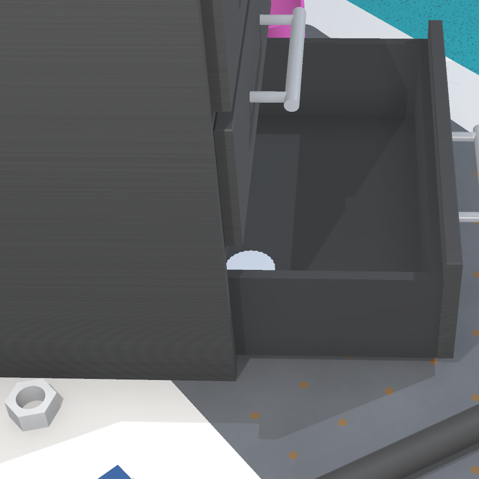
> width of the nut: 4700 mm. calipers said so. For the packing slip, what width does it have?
About 36 mm, going by the photo. Is 4700 mm a typo?
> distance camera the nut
About 821 mm.
